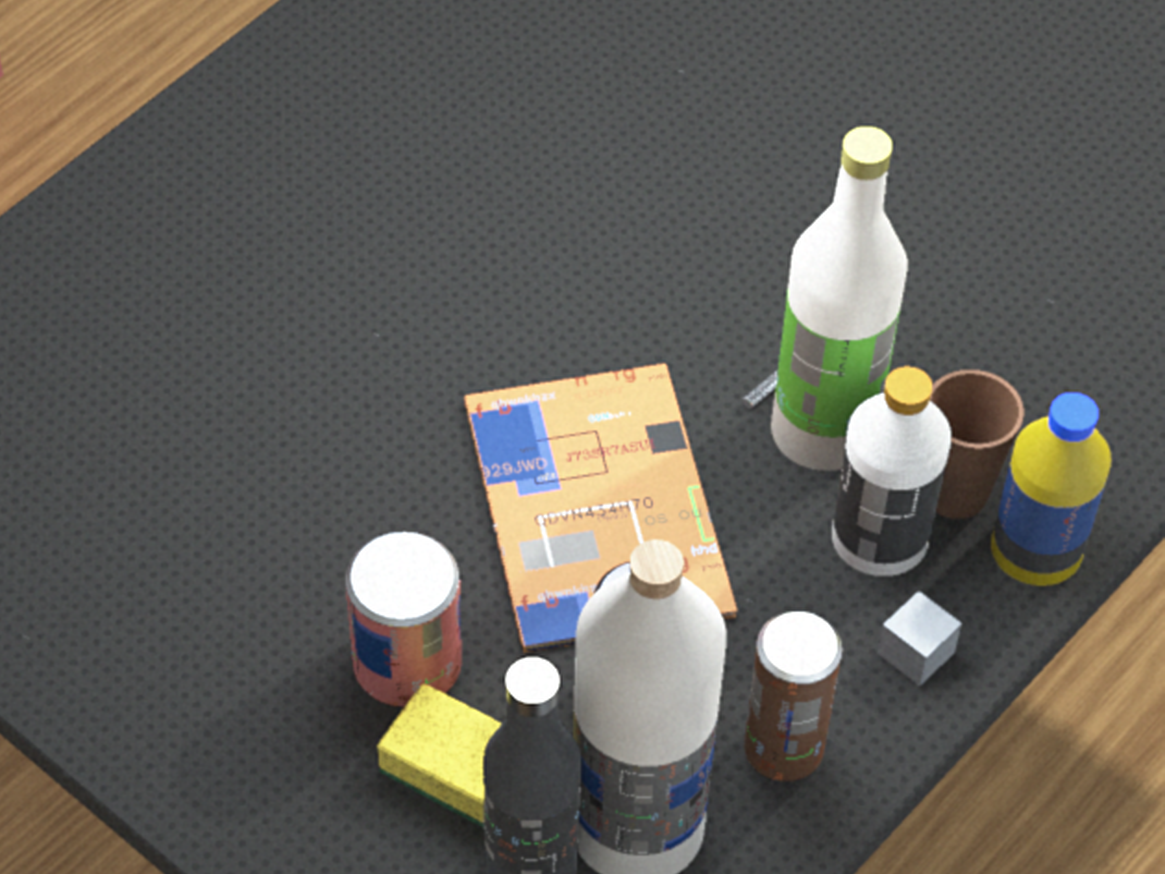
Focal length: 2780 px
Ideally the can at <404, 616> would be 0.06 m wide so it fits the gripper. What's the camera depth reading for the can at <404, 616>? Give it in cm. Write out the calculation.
Actual span ≈ 7.1 cm
Opposite edges: (350, 623), (459, 615)
Span in the image = √((459 - 350)² + (623 - 615)²) = 109 px
Depth = focal length · actual span / span in the image = 2780 · 7.1 / 109 = 181.1 cm
